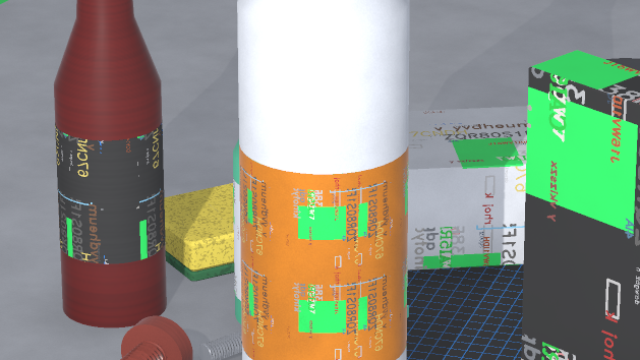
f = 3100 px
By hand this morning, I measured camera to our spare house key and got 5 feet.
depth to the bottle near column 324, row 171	5 feet.
